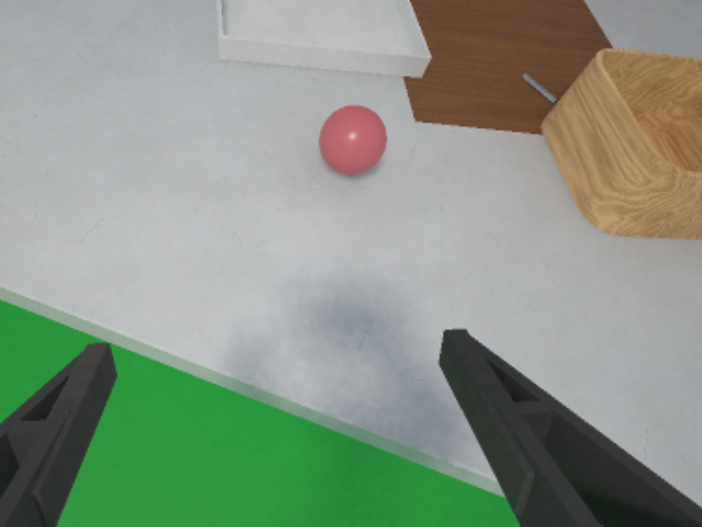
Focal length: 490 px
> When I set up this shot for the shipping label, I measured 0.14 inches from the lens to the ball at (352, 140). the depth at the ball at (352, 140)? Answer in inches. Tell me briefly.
It looks closer to 15.6 inches, so I'd double-check that 0.14 inches.
